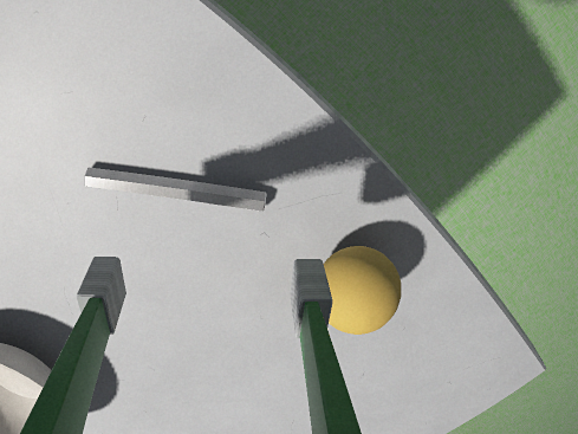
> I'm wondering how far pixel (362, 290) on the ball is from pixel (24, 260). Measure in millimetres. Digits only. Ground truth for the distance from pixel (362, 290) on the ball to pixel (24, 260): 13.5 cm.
135
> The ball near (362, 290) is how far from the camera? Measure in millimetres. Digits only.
136
